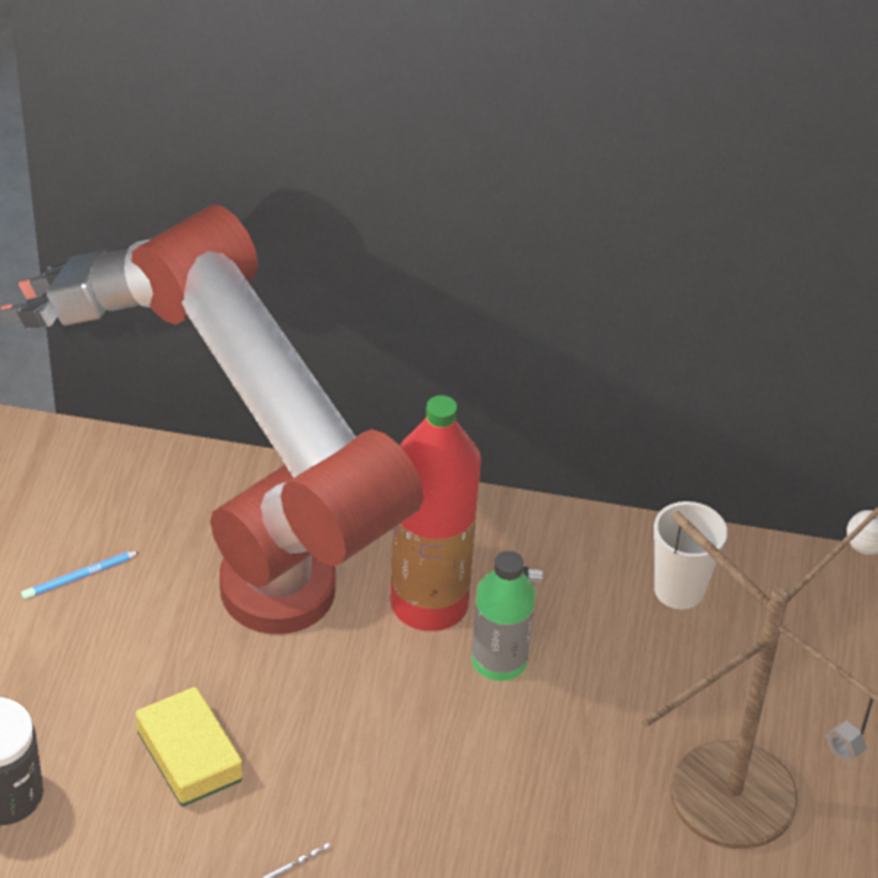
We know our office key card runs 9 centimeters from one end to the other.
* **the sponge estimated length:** 11 centimeters
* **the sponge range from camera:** 241 centimeters
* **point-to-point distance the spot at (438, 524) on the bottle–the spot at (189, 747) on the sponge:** 35 centimeters
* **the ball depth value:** 222 centimeters
